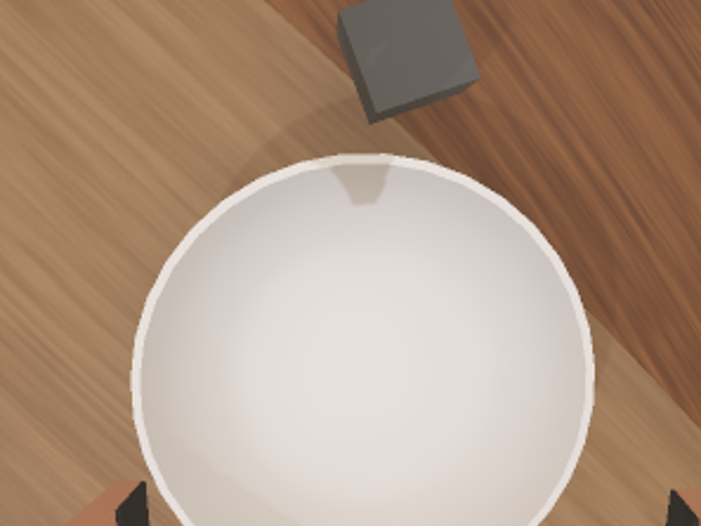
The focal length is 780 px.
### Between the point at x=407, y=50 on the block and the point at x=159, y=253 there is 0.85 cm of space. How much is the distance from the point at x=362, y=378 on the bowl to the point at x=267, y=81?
Approx. 10.8 cm.

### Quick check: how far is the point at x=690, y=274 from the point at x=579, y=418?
Approx. 7.8 cm.

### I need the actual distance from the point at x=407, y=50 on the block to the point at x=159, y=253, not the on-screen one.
Roughly 10.9 cm. The 0.85 cm figure must have the wrong number or unit.

